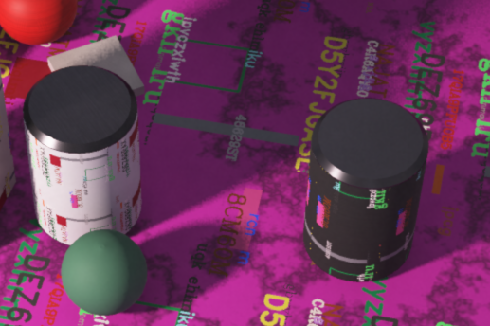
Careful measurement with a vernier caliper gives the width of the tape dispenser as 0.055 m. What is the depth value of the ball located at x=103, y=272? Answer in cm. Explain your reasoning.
True span ≈ 5.5 cm
Opposite edges: (73, 242), (134, 302)
Apparent span = √((134 - 73)² + (302 - 242)²) = 86 px
Focal length ≈ 1730 px
Depth = focal length · true span / apparent span = 1730 · 5.5 / 86 = 110.6 cm
